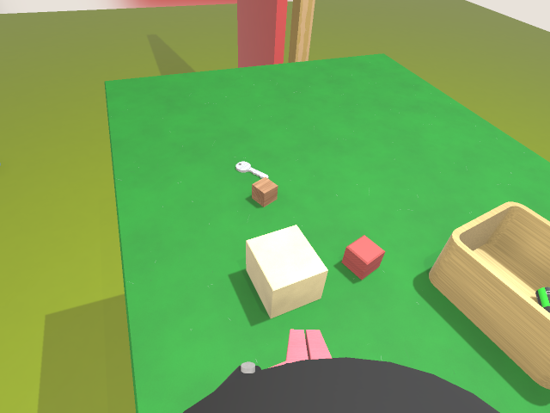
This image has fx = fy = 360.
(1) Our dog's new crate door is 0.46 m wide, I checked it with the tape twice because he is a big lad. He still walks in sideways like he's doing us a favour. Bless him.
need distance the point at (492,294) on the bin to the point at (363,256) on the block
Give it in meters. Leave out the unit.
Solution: 0.111
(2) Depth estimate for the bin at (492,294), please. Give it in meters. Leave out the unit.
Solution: 0.302
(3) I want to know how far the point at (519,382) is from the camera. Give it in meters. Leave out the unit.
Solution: 0.292
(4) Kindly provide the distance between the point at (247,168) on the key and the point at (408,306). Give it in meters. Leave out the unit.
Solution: 0.259
